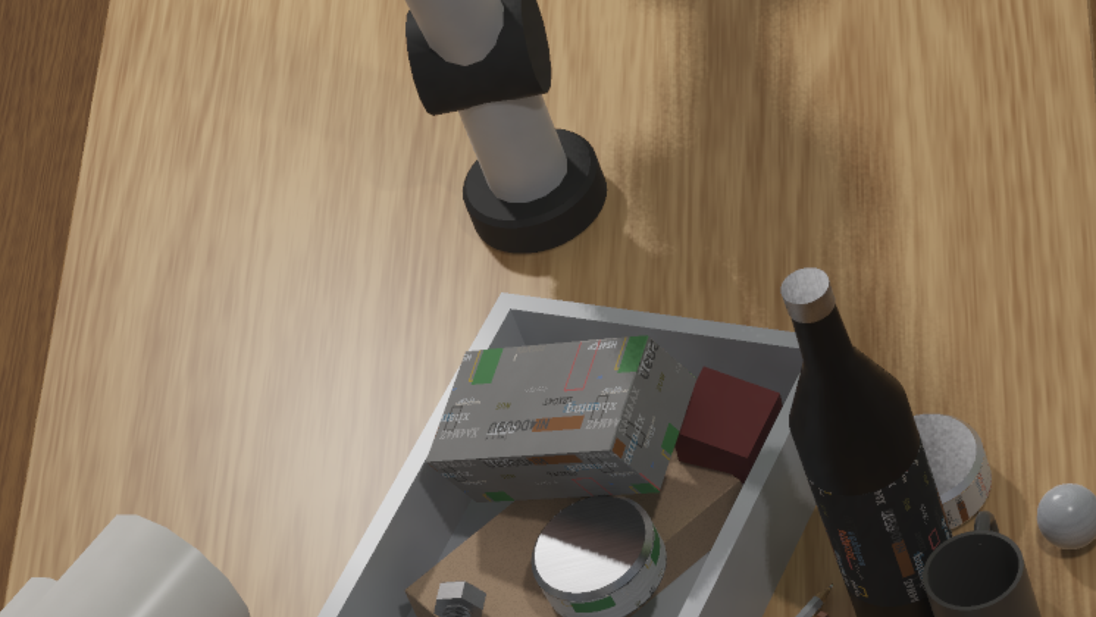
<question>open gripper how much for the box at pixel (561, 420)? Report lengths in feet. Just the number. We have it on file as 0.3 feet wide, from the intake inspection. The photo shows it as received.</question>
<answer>0.3</answer>
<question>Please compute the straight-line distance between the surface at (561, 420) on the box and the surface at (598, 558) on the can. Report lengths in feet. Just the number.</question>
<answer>0.3</answer>
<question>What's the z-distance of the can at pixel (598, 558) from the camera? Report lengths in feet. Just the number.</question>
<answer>7.8</answer>
